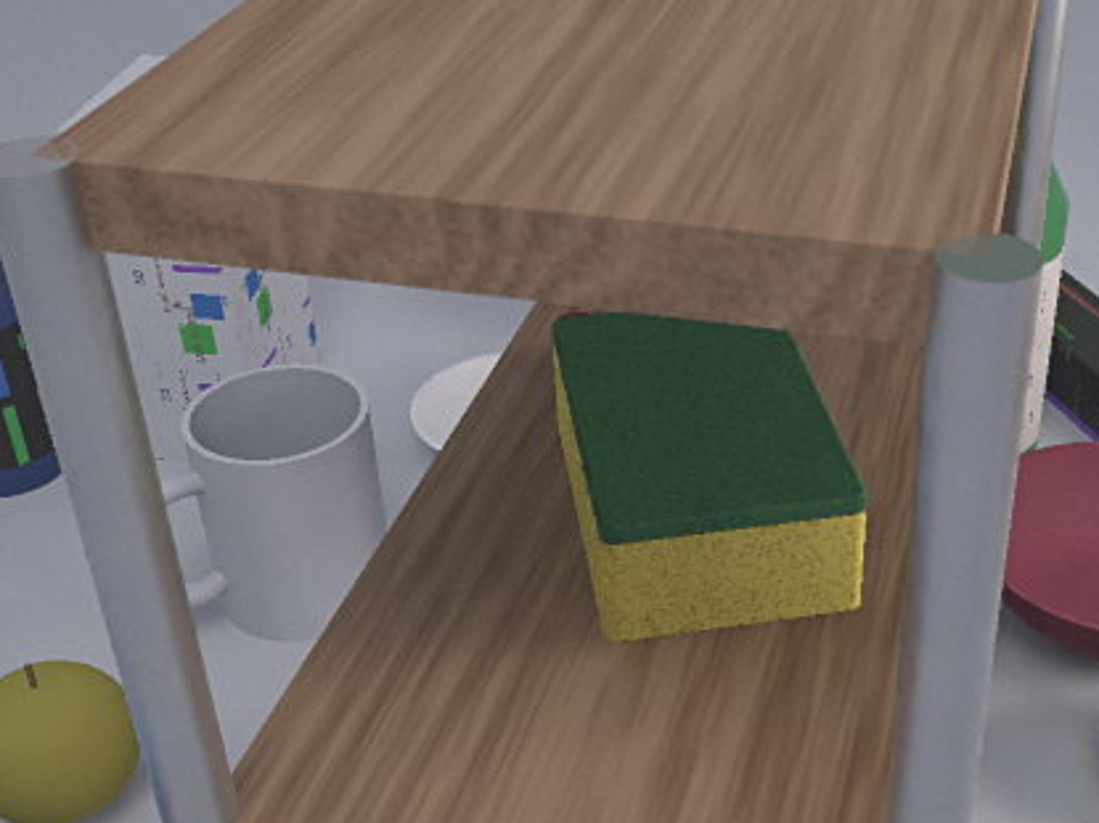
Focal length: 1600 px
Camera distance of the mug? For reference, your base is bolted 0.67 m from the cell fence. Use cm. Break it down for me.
Real size ≈ 11.4 cm
Opposite edges: (254, 369), (293, 638)
Size in pixels = √((293 − 254)² + (638 − 369)²) = 272 px
Distance from the camera = focal length × real size / size in pixels = 1600 × 11.4 / 272 = 67.1 cm
